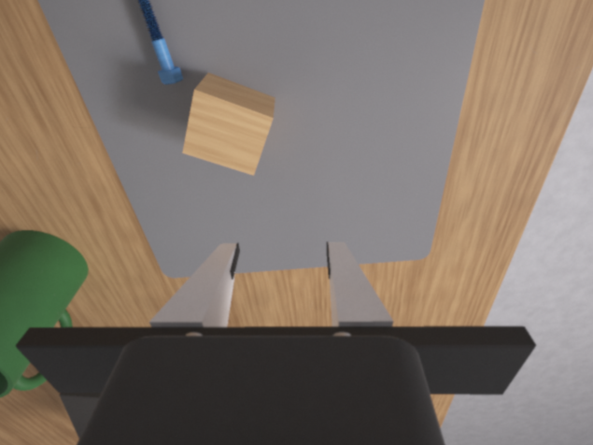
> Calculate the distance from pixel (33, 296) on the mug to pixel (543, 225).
approx. 169.9 cm
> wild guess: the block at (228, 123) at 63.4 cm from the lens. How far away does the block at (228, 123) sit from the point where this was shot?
approx. 19.5 cm
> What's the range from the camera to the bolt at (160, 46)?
approx. 19.7 cm
